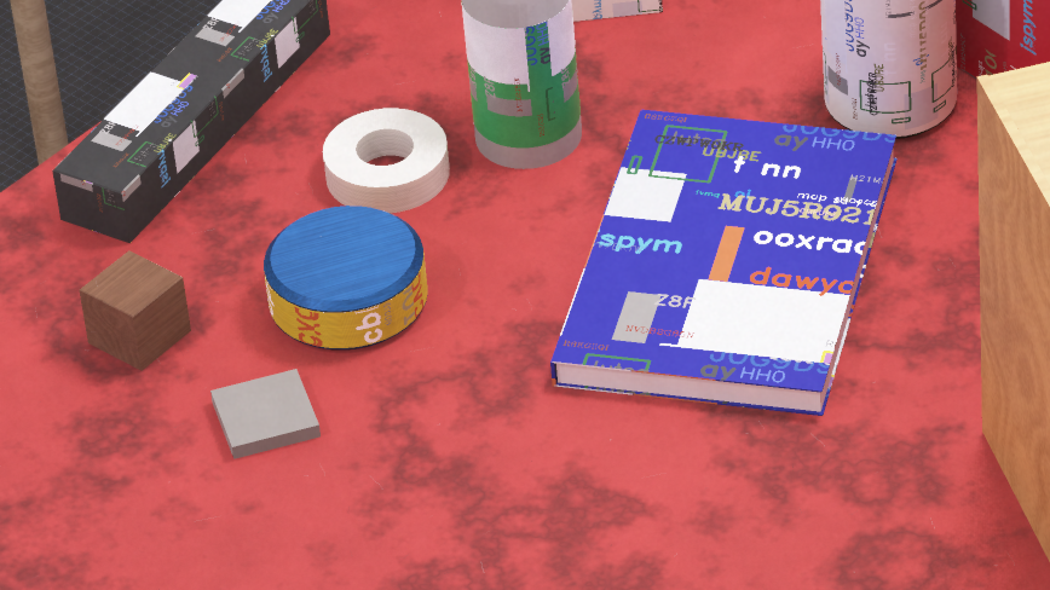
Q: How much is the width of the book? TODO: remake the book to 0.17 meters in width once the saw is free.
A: 0.15 meters
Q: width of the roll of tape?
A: 0.07 meters
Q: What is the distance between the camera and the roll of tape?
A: 2.67 meters
